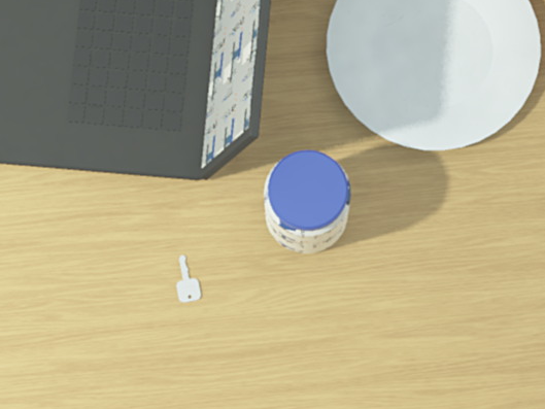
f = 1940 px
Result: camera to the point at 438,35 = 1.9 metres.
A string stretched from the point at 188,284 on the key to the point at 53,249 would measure 0.13 metres.
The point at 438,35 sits 1.9 metres from the camera.
